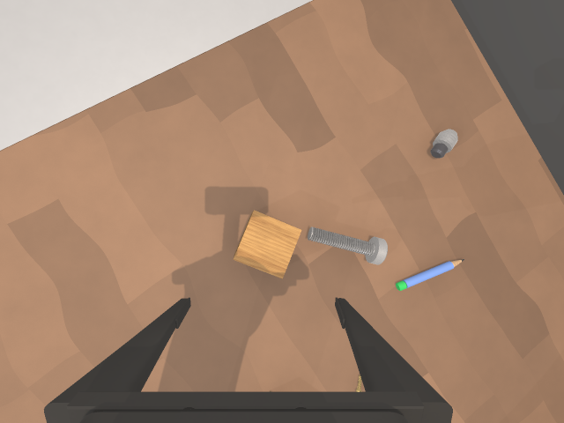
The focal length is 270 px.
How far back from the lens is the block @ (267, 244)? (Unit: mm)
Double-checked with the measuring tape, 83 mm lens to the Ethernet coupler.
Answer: 260
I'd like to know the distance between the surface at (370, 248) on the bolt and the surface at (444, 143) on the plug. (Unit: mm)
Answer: 161
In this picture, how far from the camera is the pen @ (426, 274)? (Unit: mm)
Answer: 328
